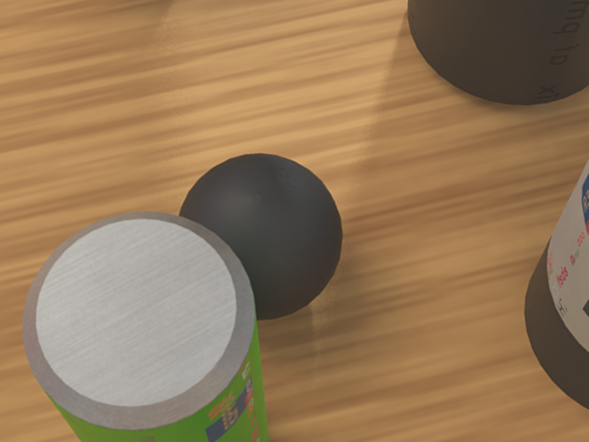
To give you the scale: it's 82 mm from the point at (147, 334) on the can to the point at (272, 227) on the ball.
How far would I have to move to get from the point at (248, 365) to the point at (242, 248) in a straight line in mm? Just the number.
73
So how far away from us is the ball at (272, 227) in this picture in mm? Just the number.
264
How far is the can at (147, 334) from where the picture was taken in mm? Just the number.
186
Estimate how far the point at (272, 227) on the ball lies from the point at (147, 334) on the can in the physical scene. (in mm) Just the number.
82
